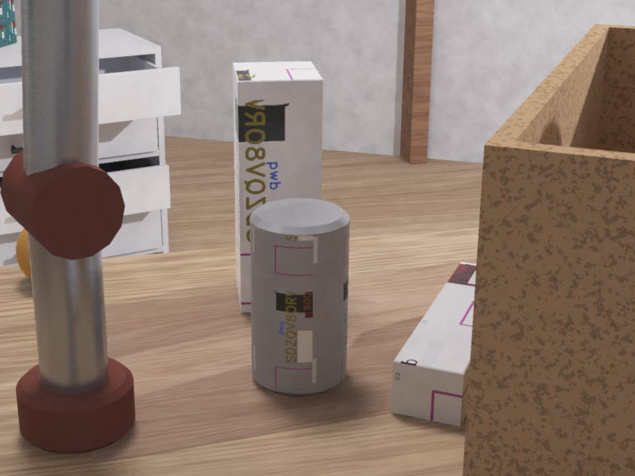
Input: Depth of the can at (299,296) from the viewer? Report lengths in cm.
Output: 67.5
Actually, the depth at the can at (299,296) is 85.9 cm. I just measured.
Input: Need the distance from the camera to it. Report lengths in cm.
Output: 85.9
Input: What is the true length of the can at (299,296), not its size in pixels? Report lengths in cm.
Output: 16.8
